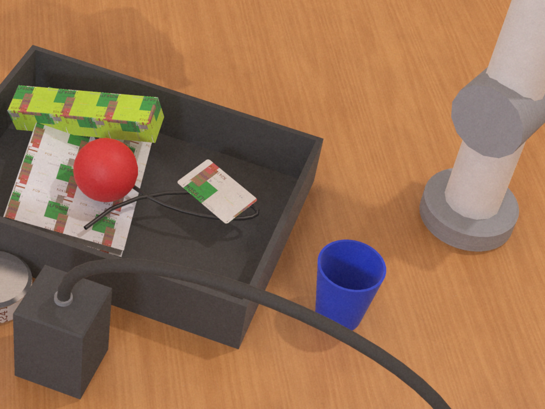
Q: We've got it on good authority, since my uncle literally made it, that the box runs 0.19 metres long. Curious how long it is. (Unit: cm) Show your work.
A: Real span ≈ 19.0 cm, as given
There's nothing to calculate: the length is 19.0 cm.
